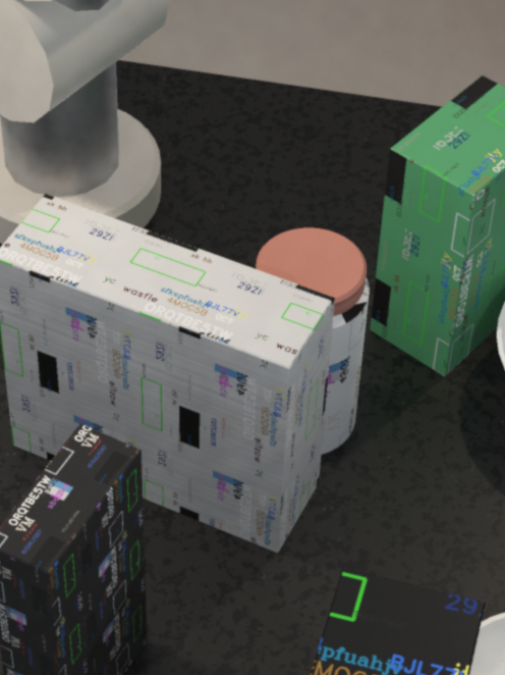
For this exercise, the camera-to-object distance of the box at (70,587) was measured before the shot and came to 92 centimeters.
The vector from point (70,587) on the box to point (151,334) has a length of 17.3 centimeters.
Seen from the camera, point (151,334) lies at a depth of 102.7 centimeters.
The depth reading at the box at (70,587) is 92 centimeters.
